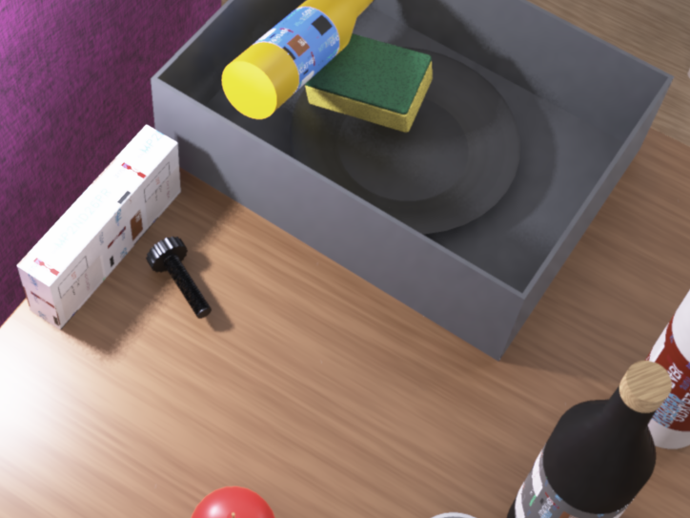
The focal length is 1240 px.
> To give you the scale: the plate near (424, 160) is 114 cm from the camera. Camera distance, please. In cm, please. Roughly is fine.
114
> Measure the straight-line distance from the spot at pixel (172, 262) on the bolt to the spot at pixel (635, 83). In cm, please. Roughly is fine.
44
